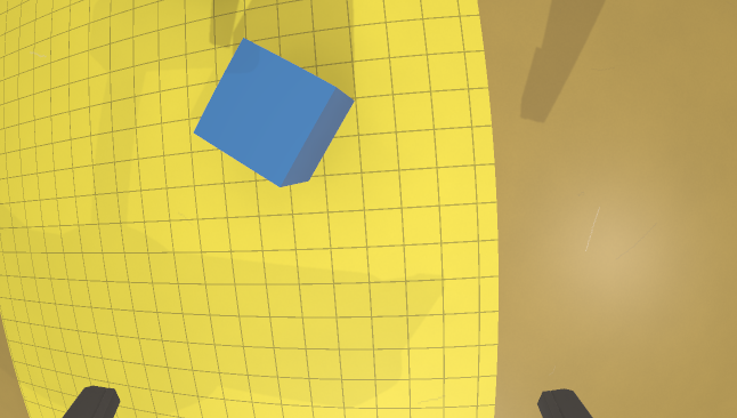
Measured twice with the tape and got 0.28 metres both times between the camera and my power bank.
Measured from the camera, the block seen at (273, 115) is 0.133 metres away.
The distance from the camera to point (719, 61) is 0.142 metres.
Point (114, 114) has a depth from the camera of 0.177 metres.
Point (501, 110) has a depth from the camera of 0.157 metres.
